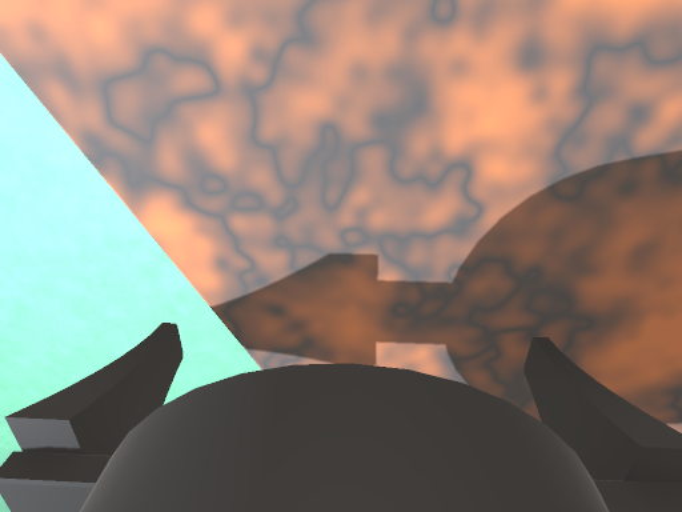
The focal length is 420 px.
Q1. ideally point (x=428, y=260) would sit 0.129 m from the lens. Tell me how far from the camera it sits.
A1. 0.106 m.

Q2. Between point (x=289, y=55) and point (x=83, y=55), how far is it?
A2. 0.042 m.

